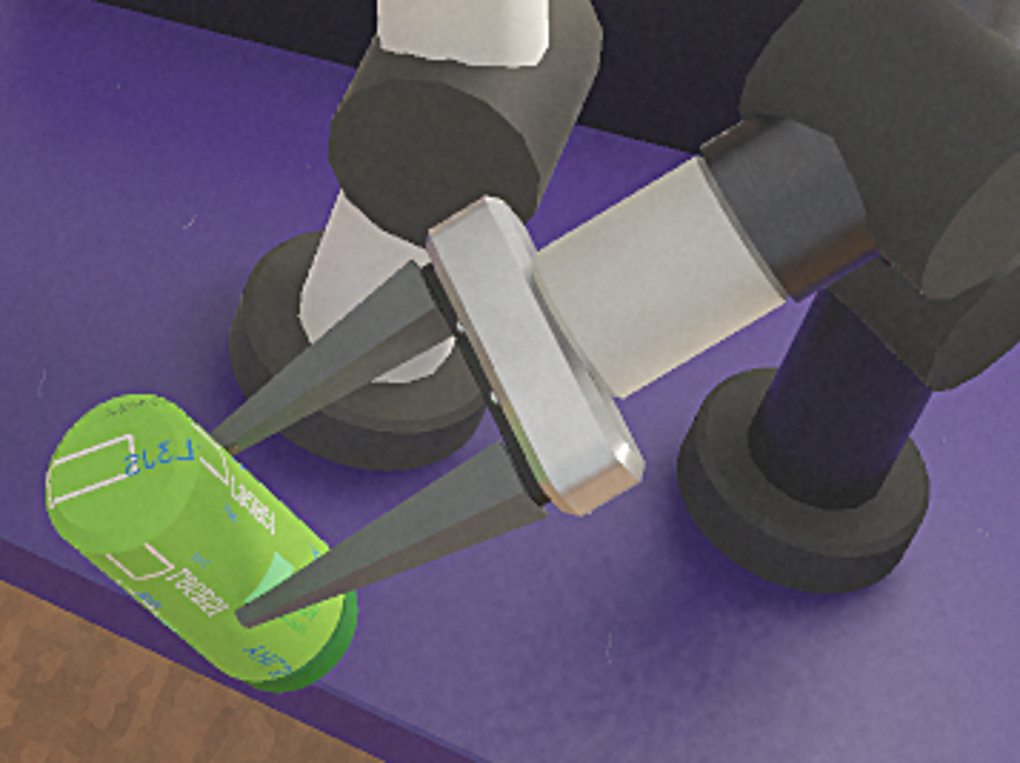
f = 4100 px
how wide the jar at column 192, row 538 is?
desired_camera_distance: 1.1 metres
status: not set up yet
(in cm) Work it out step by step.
Distance from the camera: about 148.3 cm
Endpoints: (147, 607), (261, 483)
Size in the image = sqrt((261 - 147)^2 + (607 - 483)^2) = 168 px
True size = distance from the camera * size in the image / focal length = 148.3 * 168 / 4100 = 6.1 cm
